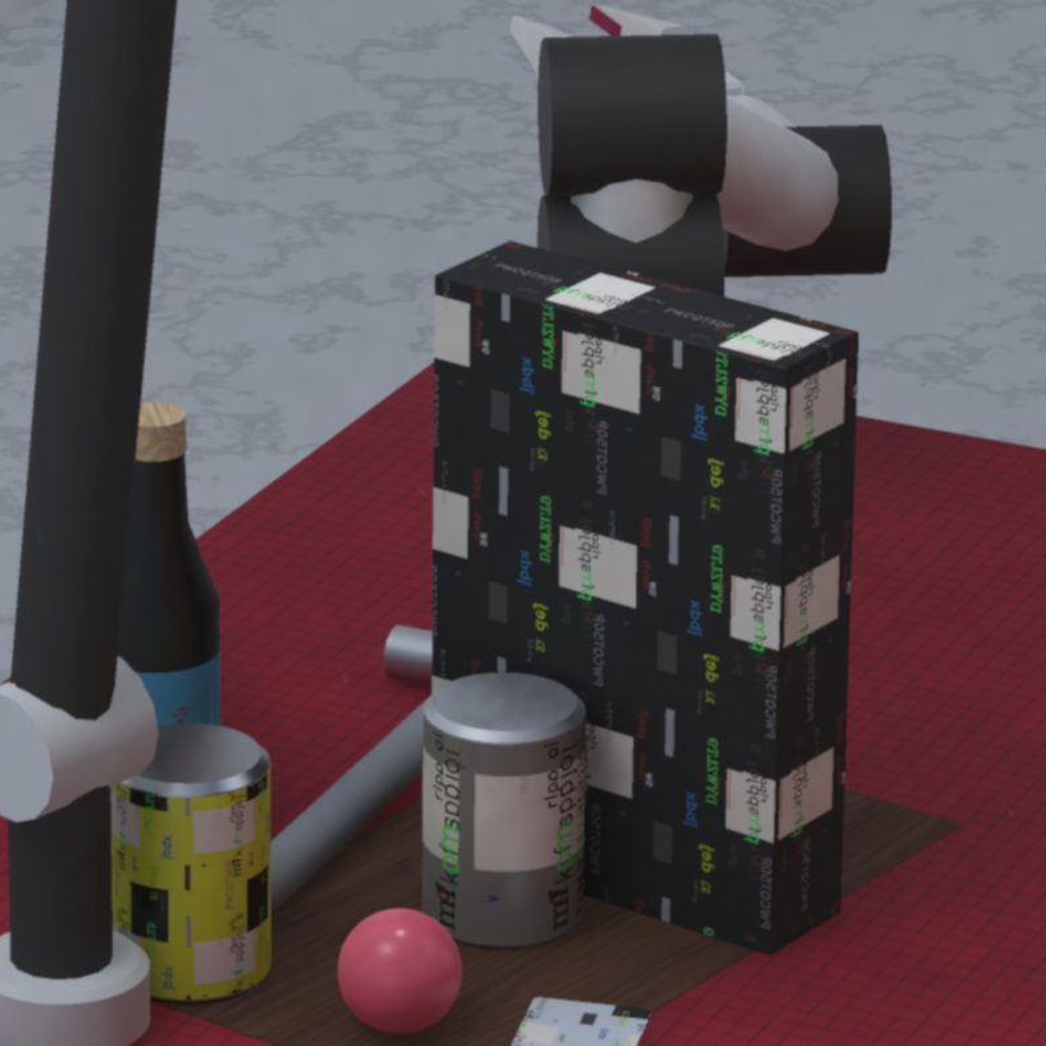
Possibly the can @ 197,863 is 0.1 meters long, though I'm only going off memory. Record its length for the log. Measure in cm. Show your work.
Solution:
Depth ~ 317.6 cm
Endpoints: (191, 724), (191, 1004)
Span in the image = 1004 - 724 = 280 px
Focal length ~ 7040 px
Actual span = depth * span in the image / focal length = 317.6 * 280 / 7040 = 12.6 cm
